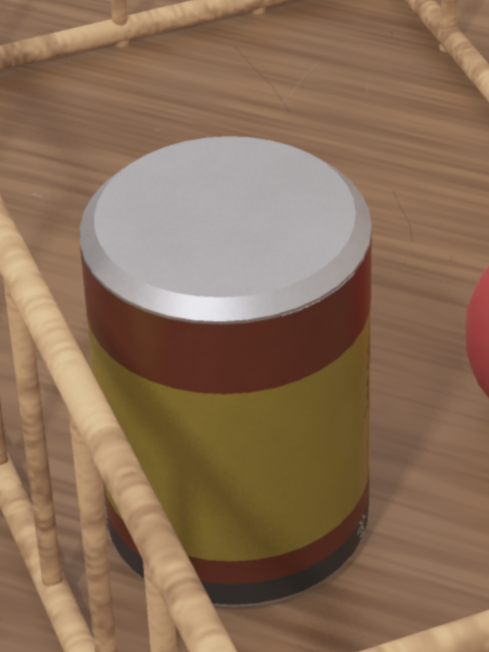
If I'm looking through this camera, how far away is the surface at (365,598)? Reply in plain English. Somewhere near 62.6 centimetres.
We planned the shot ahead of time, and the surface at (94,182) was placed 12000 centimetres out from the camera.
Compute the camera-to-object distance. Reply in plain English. About 77.3 centimetres, going by the photo. Is 12000 centimetres a typo?
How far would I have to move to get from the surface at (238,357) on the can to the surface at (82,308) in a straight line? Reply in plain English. approx 17 centimetres
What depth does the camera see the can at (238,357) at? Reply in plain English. About 56.1 centimetres from the camera.
